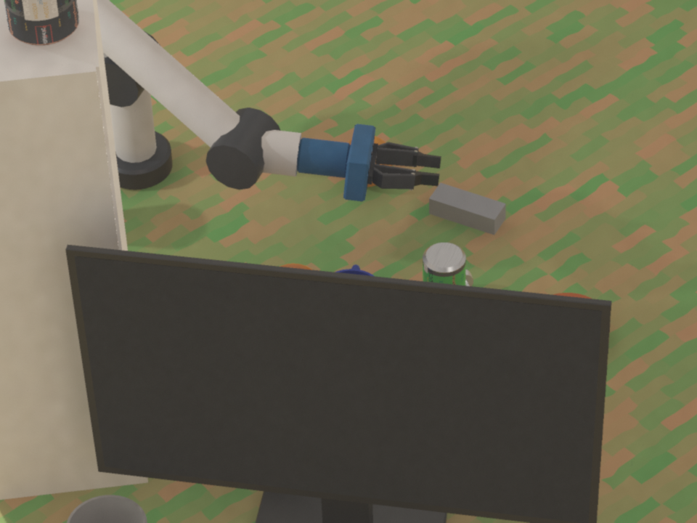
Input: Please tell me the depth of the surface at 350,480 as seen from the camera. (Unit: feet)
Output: About 9 ft.
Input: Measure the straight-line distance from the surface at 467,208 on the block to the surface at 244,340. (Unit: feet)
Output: About 2.2 ft.
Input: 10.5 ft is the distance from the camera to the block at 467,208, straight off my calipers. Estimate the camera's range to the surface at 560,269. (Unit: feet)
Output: About 10.3 ft.
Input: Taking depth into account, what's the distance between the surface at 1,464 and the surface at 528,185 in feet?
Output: About 2.8 ft.
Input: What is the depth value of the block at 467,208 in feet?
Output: 10.5 ft.
